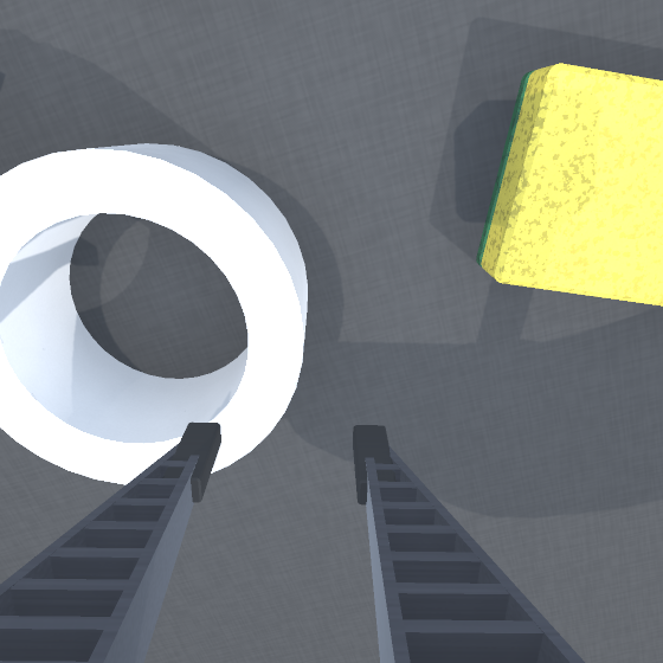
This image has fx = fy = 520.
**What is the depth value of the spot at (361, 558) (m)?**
0.255

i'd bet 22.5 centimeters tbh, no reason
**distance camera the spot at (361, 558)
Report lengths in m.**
0.255

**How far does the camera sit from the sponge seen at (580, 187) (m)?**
0.166

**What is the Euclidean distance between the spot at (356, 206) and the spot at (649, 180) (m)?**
0.096

